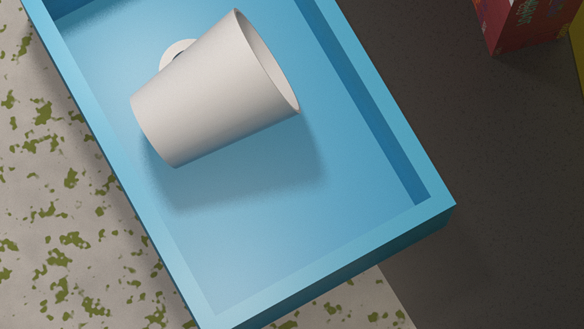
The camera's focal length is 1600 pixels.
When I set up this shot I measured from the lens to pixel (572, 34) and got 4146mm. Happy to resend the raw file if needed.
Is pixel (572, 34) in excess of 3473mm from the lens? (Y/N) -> Y
